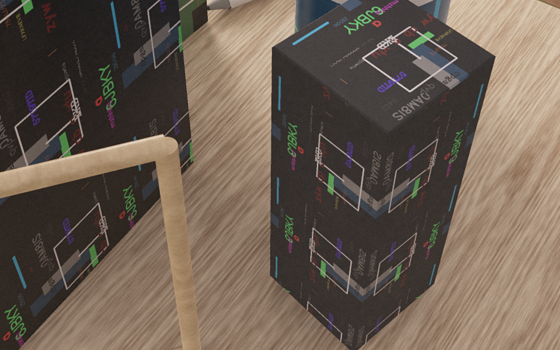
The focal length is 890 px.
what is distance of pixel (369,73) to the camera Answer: 385 millimeters or so.
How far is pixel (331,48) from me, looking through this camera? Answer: 395 millimeters from the camera.
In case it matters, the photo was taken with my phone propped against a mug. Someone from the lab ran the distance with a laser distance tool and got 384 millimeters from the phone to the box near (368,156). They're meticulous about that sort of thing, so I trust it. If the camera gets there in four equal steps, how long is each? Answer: It works out to 96 millimeters.
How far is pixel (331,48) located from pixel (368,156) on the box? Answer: Straight line: 52 millimeters.
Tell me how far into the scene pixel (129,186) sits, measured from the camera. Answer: That's 535 millimeters.
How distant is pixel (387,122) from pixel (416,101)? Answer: 18 millimeters
